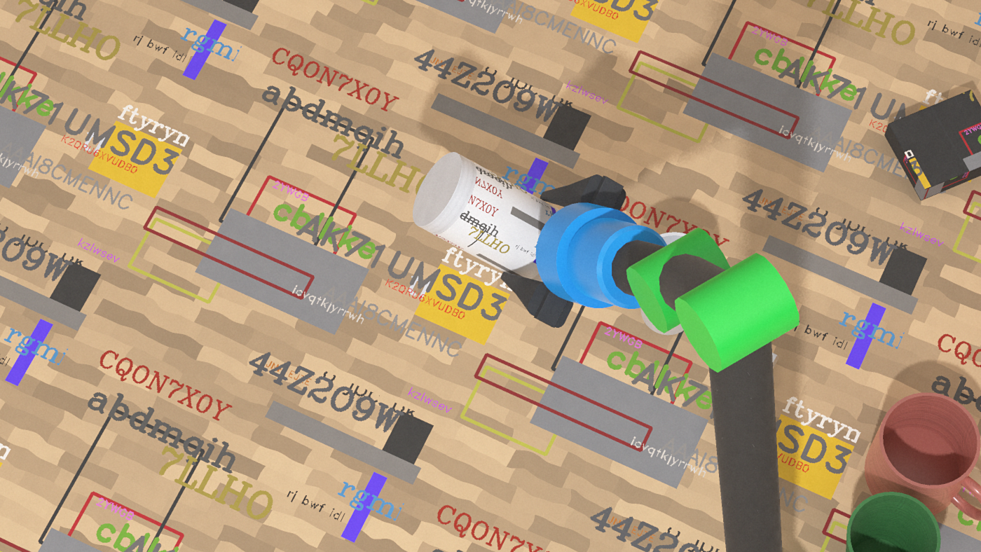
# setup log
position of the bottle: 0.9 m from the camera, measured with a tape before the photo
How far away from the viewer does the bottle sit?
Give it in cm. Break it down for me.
Distance from the camera ≈ 90.0 cm, as given
So the depth is 90.0 cm.
